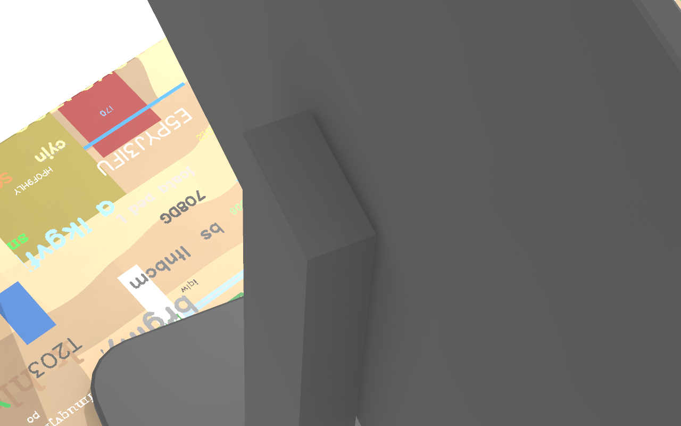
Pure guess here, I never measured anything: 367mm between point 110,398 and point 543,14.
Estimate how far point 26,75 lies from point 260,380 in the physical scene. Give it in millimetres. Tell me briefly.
approx 1426 mm
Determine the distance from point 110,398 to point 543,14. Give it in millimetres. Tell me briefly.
Looks like 493 mm.
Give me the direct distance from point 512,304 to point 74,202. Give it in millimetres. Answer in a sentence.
It comes to 469 mm.
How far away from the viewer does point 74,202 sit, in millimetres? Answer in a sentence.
I'd say 922 mm.
